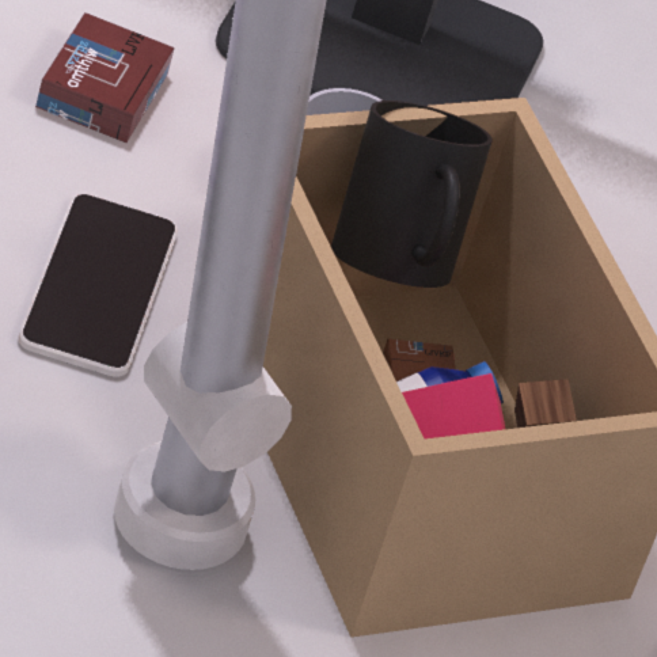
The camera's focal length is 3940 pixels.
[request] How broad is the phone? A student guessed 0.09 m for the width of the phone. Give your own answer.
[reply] Around 0.08 m
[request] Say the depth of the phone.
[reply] Around 2.67 m
